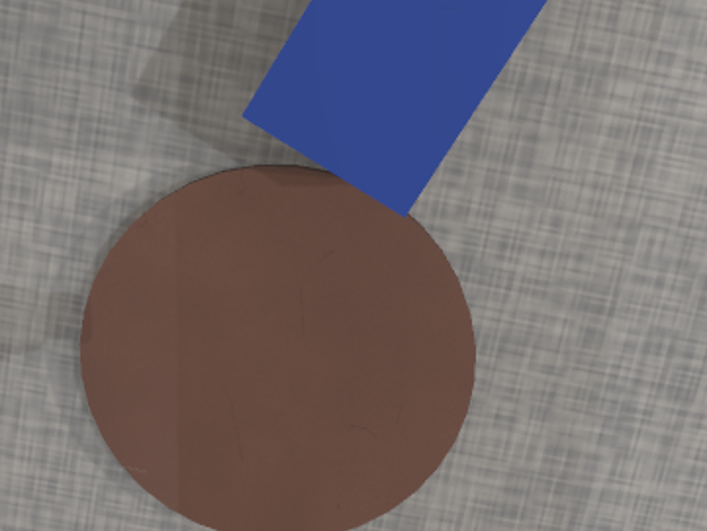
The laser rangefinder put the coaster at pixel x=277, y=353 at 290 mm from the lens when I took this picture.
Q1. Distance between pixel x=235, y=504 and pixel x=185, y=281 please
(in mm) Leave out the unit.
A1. 75

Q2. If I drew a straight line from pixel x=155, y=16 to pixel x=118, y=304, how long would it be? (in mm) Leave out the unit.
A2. 86

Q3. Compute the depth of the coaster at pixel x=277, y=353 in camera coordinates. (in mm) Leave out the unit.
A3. 290

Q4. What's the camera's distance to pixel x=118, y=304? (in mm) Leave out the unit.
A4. 287

